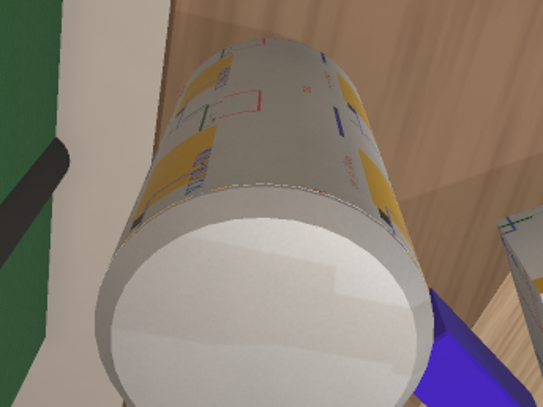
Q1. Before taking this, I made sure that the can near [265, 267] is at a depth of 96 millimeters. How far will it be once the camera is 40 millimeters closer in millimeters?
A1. 56 millimeters

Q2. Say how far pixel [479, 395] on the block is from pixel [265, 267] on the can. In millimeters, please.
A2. 130 millimeters

